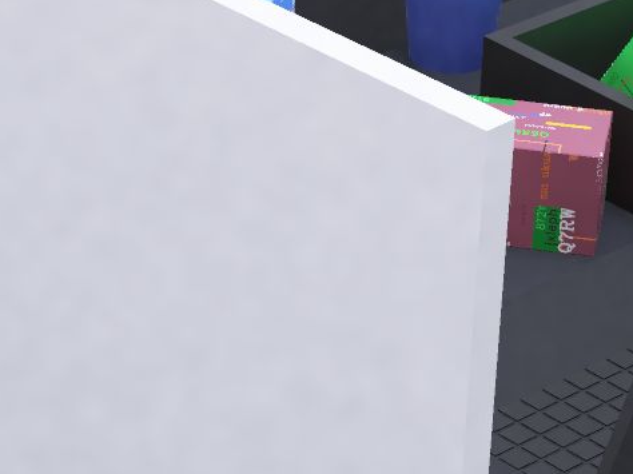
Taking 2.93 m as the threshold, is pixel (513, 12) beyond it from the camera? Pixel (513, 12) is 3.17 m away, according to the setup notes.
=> yes
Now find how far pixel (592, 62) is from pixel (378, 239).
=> roughly 0.96 m
